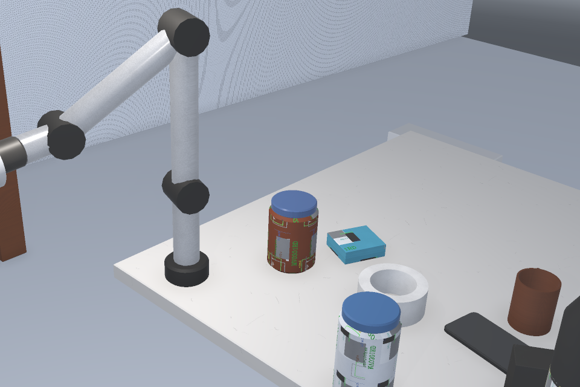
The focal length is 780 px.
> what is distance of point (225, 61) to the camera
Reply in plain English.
The depth is 4364 millimetres.
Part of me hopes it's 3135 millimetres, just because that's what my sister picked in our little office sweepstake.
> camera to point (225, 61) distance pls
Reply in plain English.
4364 millimetres or so.
